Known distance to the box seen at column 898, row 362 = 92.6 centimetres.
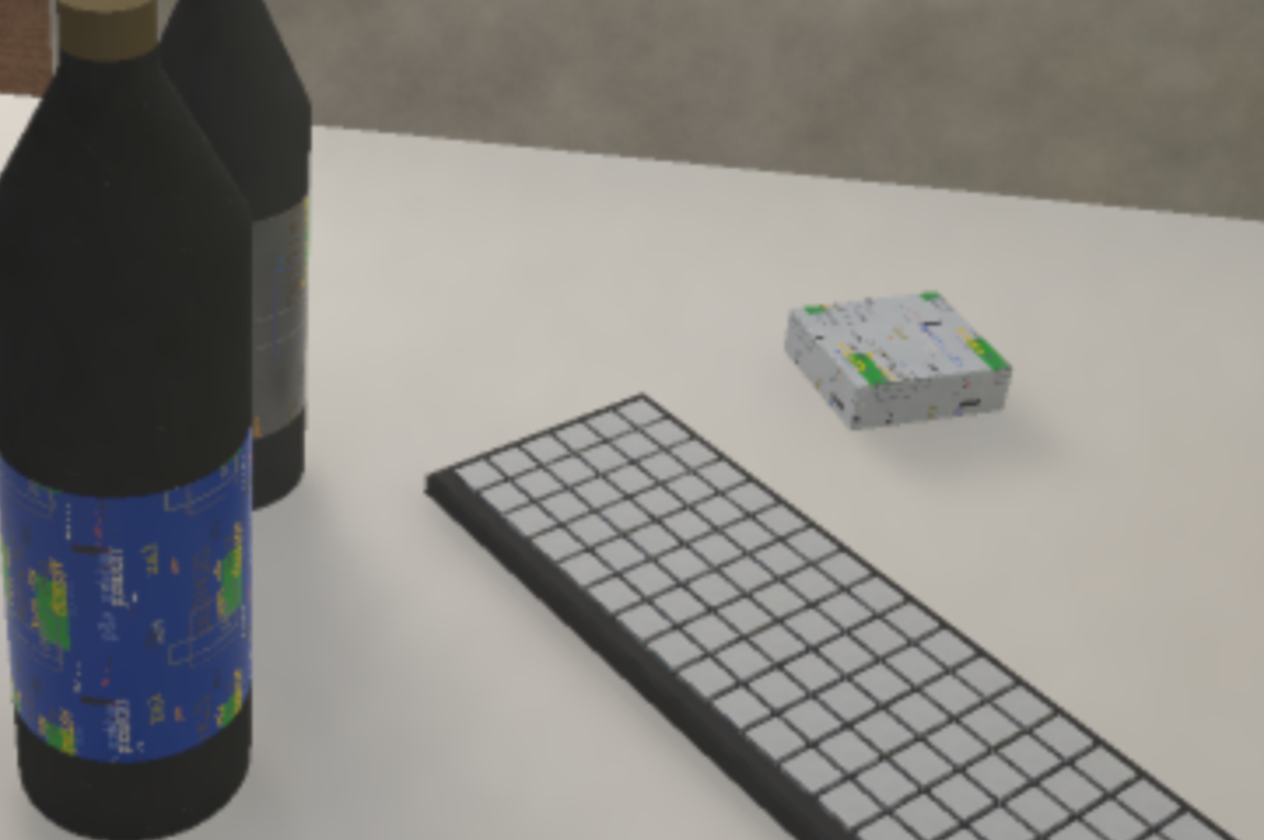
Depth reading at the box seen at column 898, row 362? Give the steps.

Depth ≈ 92.6 cm (given)
There's nothing to calculate: the depth is 92.6 cm.
